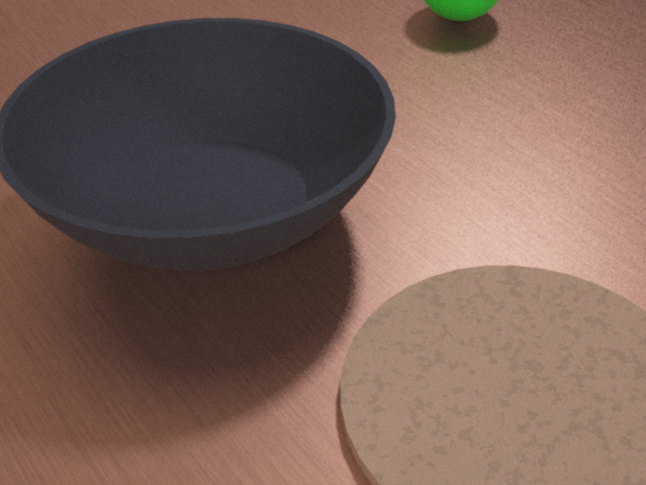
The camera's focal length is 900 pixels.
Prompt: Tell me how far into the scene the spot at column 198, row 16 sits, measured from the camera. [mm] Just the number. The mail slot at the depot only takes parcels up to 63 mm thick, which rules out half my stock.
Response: 414

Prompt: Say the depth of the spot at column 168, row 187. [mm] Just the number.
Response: 309

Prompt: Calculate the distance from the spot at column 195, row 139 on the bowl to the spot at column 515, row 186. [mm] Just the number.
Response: 116

